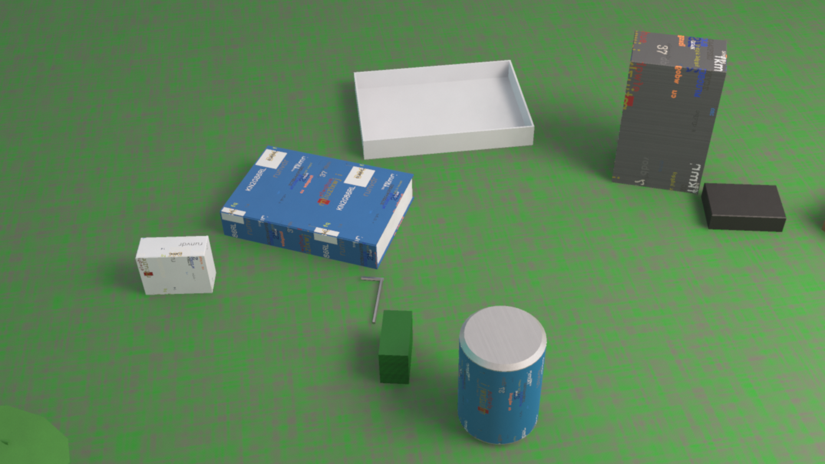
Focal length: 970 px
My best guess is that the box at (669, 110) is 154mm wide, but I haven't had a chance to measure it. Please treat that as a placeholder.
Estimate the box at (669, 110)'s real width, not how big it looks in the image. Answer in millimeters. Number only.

99

